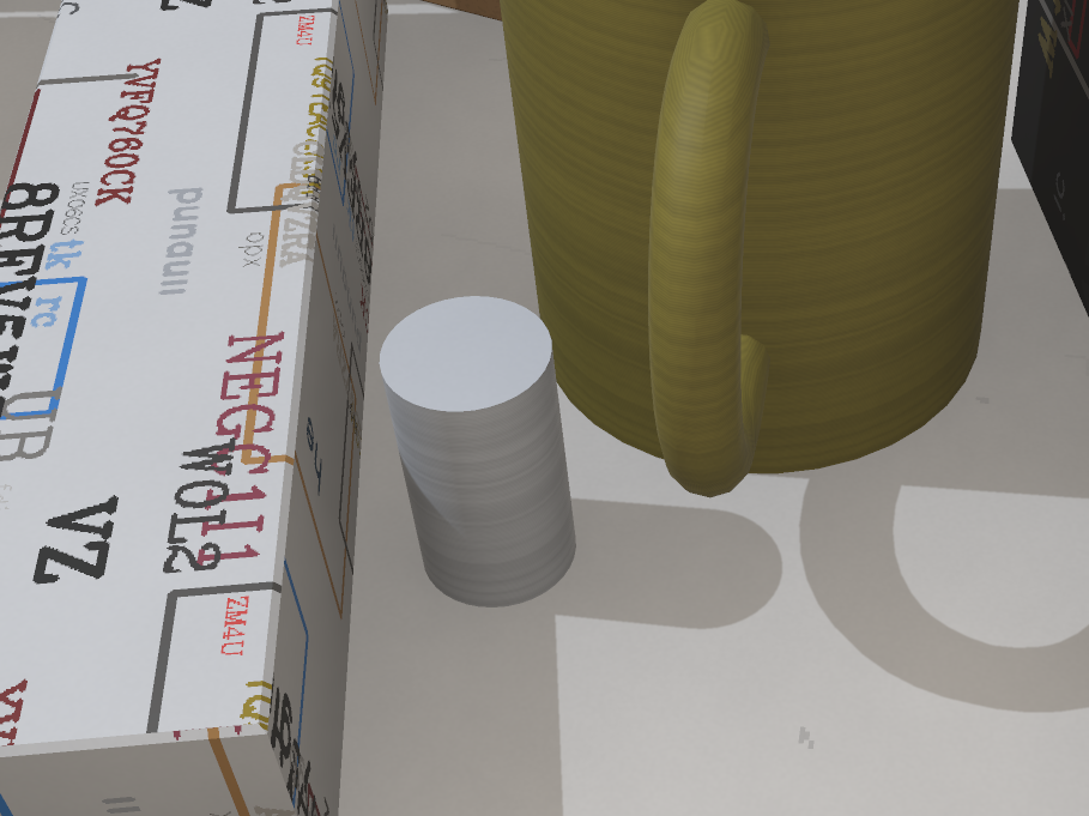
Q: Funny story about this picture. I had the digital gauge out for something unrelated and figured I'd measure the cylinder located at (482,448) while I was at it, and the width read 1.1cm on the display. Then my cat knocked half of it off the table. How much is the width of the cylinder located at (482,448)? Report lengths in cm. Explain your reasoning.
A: True size ≈ 1.1 cm (from the question)
So the width is 1.1 cm.
